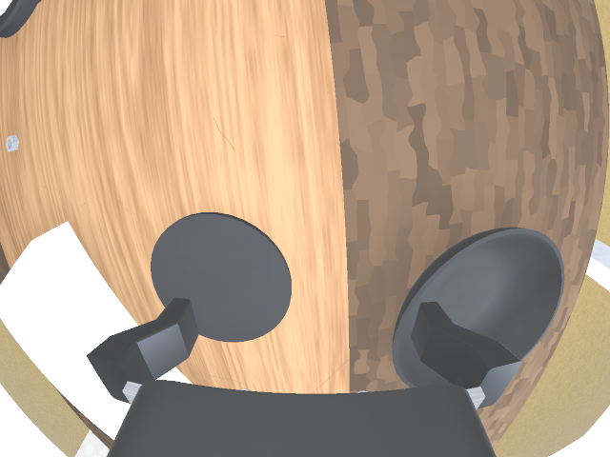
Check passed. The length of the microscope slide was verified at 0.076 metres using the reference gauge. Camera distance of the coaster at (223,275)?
Roughly 0.173 metres.

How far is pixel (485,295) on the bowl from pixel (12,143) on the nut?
0.391 metres or so.

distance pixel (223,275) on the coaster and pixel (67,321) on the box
It's about 0.128 metres.

